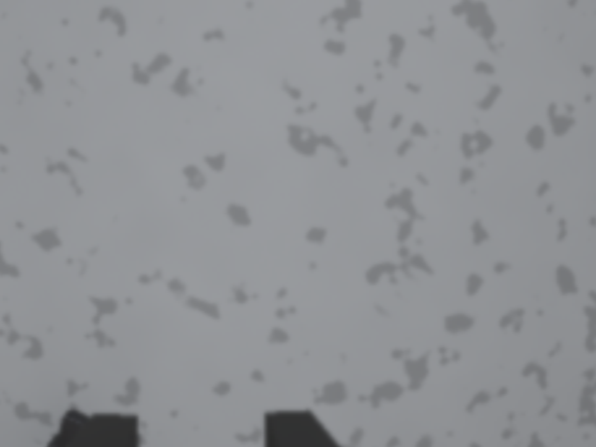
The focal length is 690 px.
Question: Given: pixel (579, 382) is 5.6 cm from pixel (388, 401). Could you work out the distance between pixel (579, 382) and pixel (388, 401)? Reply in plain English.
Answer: 5.6 cm, going by the figure you gave.

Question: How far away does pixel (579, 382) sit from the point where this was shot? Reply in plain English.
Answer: Depth: 18.3 cm.

